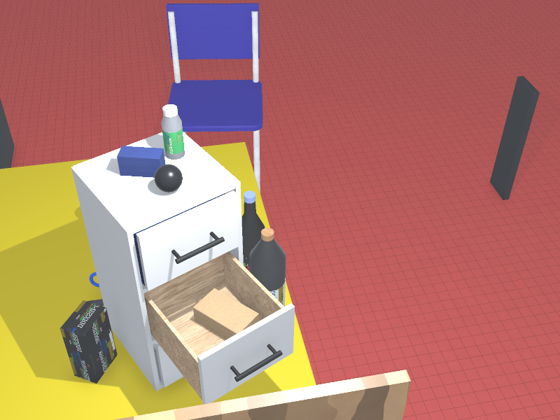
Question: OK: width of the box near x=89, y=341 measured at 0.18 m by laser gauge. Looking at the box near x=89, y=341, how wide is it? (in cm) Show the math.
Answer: True span = 18.0 cm (given)
There's nothing to calculate: the width is 18.0 cm.
